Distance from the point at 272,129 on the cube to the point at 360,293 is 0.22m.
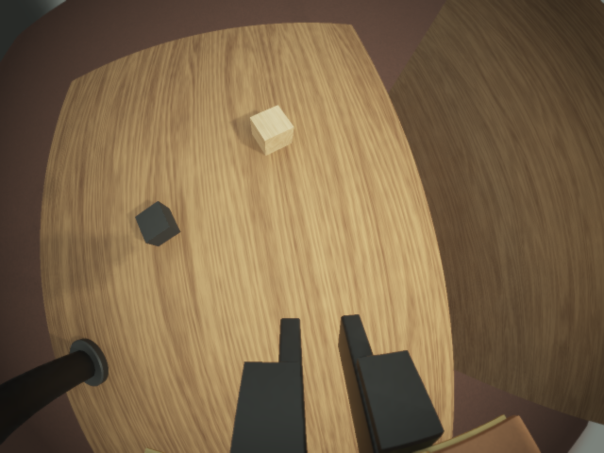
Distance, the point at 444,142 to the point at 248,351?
about 0.566m

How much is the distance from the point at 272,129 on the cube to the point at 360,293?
0.22m

